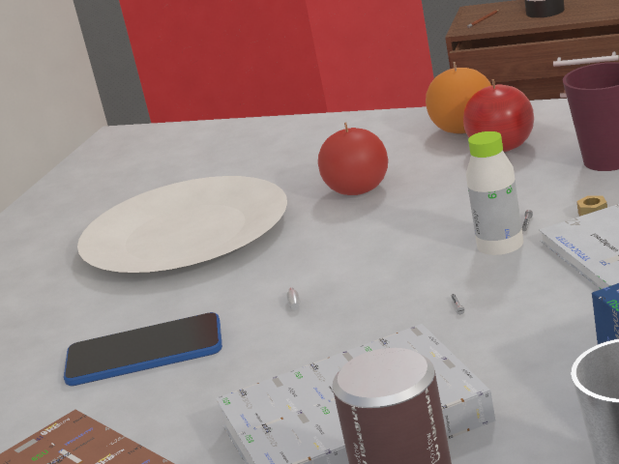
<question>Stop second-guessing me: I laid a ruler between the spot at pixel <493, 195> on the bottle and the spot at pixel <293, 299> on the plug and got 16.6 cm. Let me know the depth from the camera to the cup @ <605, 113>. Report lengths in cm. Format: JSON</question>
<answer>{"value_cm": 103.9}</answer>
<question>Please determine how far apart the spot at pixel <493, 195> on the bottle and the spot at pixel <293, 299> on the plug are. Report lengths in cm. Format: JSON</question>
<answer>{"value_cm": 16.6}</answer>
